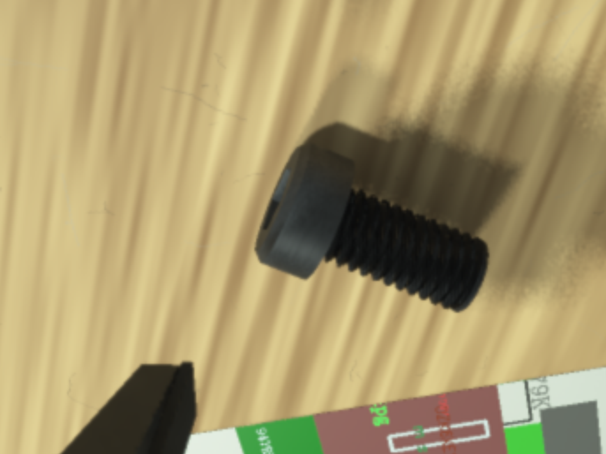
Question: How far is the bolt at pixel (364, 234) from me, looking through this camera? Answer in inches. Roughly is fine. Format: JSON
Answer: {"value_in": 6}

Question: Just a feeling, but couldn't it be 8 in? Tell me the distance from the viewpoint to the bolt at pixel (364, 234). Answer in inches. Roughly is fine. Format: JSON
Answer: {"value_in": 6}

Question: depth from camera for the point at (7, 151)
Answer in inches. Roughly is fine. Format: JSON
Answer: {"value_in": 7}

